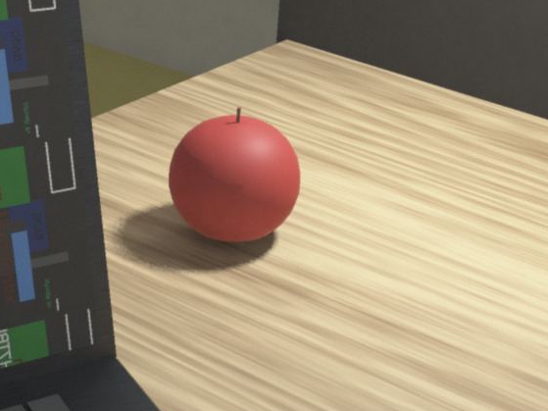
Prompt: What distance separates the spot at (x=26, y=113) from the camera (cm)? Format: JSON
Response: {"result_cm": 57.7}

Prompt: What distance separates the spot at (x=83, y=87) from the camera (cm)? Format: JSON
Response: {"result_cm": 59.1}

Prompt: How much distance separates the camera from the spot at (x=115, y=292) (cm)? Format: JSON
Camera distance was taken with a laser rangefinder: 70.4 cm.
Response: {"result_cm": 70.4}

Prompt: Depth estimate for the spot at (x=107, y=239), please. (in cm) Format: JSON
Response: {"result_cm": 76}

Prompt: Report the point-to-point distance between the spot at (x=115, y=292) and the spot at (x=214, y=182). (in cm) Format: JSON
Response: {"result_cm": 8.9}

